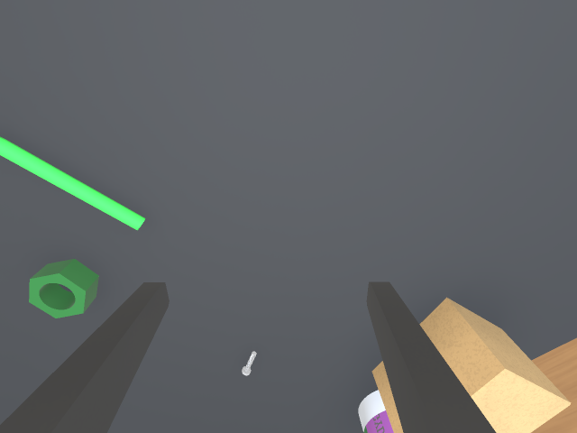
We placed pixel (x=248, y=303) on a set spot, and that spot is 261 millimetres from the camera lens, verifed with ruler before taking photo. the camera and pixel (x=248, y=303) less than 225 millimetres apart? no
